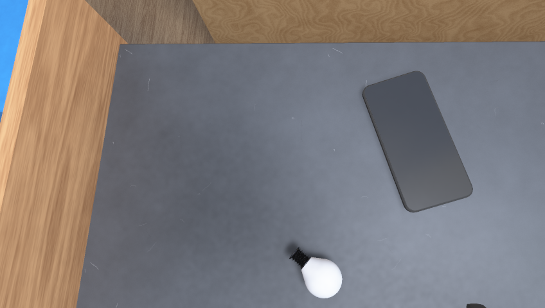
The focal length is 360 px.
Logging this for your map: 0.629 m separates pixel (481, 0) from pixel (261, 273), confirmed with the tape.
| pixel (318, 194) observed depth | 0.363 m. |
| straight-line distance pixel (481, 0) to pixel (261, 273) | 0.629 m. |
